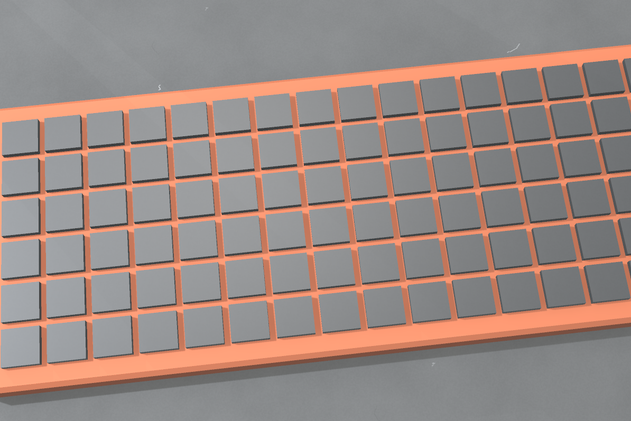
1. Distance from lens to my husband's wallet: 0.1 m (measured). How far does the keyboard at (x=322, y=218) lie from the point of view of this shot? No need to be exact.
0.39 m
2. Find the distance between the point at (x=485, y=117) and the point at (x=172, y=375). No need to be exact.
0.18 m
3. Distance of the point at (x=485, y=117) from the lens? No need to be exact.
0.41 m
